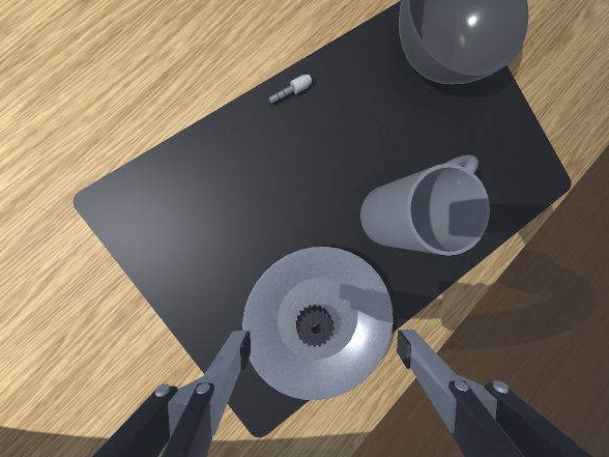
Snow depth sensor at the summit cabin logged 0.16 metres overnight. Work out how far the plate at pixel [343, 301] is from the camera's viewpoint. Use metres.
0.28 metres
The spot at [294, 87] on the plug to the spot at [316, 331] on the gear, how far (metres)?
0.26 metres
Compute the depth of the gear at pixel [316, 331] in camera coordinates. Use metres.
0.26 metres
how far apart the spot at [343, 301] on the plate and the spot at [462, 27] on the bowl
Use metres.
0.35 metres
